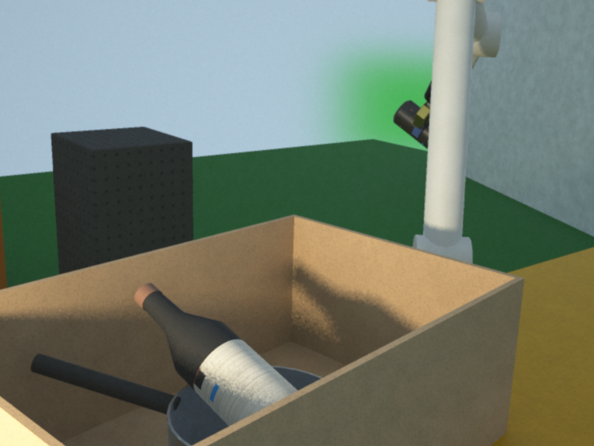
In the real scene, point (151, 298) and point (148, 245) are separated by 202.3 cm, point to point.
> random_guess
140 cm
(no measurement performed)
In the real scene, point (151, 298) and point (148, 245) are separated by 202.3 cm, point to point.
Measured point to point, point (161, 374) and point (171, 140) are 194.9 cm apart.
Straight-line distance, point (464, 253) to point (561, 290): 41.3 cm.
